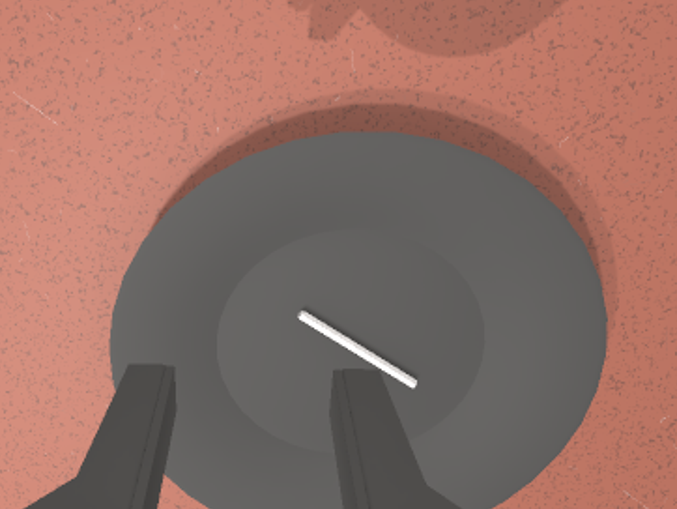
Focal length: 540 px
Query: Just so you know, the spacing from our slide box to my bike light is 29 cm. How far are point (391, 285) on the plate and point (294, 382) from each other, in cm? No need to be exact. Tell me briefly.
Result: About 7 cm, straight-line.
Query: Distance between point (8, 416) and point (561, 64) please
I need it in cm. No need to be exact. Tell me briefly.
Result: About 30 cm apart.
